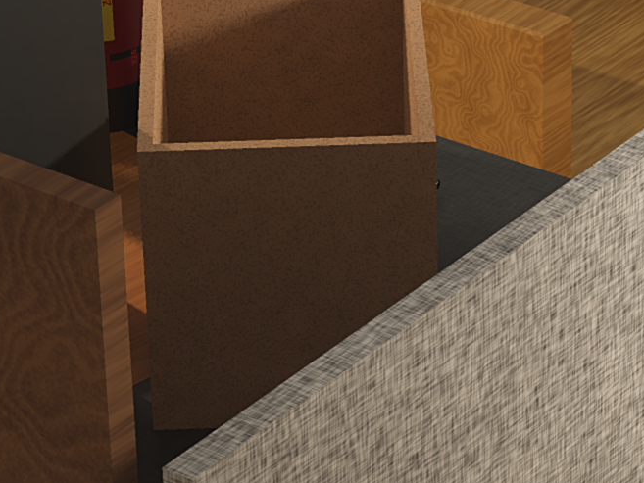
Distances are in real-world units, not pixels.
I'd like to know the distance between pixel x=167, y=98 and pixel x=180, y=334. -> ~0.29 meters.
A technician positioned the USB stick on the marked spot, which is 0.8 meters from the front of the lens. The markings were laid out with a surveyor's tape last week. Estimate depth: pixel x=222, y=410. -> ~2.5 meters.
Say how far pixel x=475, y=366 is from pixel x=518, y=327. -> ~0.04 meters.
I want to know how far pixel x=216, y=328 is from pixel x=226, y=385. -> ~0.05 meters.
